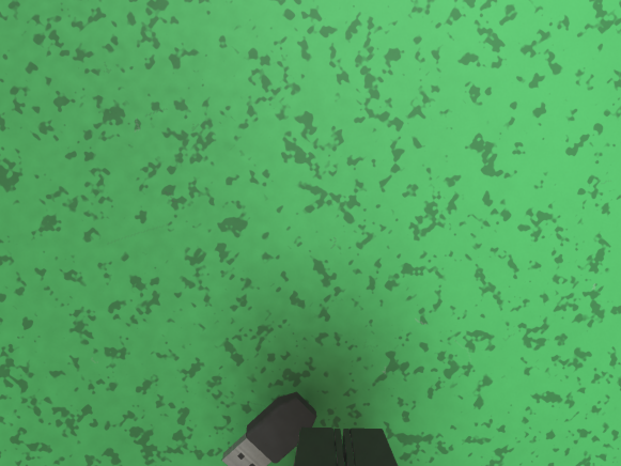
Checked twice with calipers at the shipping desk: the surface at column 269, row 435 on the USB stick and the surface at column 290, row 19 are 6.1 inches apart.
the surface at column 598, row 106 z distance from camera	7.9 inches
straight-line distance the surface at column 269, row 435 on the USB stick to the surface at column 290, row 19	6.1 inches
